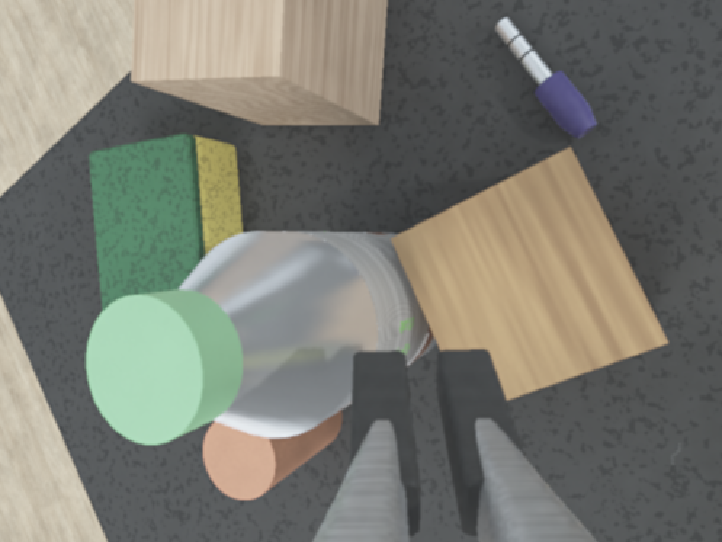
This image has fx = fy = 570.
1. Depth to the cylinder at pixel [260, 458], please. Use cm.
The cylinder at pixel [260, 458] has a depth from the camera of 20.6cm.
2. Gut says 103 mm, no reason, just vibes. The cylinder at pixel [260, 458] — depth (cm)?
The cylinder at pixel [260, 458] sits 20.6cm from the camera.
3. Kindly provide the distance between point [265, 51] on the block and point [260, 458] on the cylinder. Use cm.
The Euclidean distance from point [265, 51] on the block to point [260, 458] on the cylinder measures 13.8cm.
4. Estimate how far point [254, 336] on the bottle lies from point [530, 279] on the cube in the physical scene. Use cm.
The distance from point [530, 279] on the cube to point [254, 336] on the bottle is 8.3cm.
